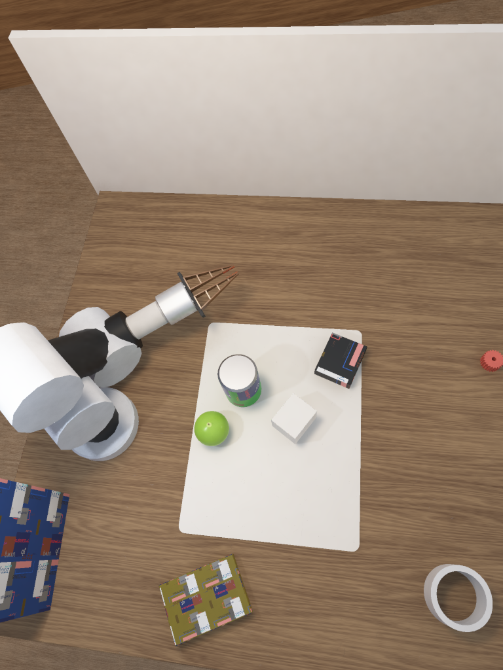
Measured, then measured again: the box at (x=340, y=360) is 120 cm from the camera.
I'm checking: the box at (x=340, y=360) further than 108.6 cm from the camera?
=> Yes.
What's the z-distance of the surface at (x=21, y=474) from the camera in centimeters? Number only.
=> 119.4
